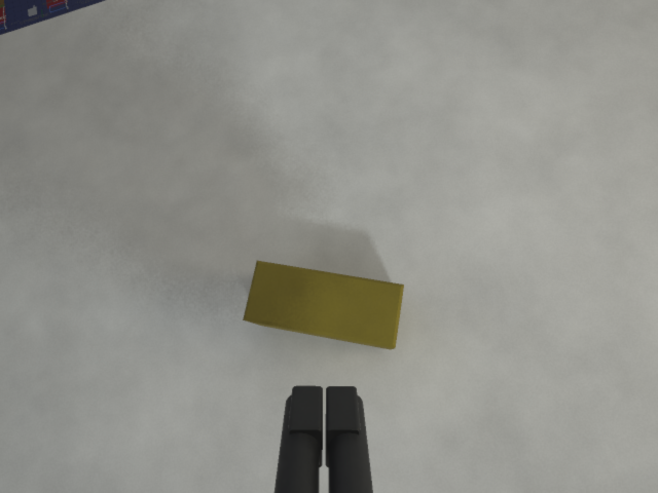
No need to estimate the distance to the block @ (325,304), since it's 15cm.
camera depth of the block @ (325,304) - 15cm
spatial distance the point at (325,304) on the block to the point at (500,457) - 9.3cm
